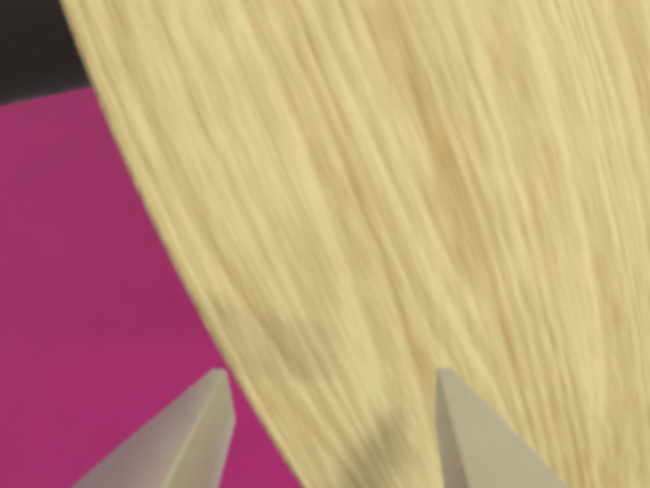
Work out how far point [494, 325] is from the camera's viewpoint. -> The depth is 4.9 inches.
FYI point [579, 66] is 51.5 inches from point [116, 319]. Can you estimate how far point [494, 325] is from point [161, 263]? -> Straight line: 45.2 inches.
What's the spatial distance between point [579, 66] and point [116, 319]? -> Based on your figure, 51.5 inches.
